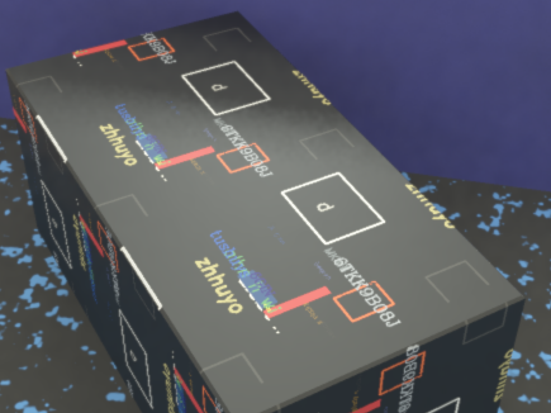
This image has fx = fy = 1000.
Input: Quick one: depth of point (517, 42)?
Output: 36.2 cm
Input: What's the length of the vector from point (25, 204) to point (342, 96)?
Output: 12.9 cm
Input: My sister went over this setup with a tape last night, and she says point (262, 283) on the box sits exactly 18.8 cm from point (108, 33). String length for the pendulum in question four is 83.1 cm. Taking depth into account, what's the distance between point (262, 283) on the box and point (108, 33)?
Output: 18.8 cm
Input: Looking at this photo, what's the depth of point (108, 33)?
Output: 43.2 cm
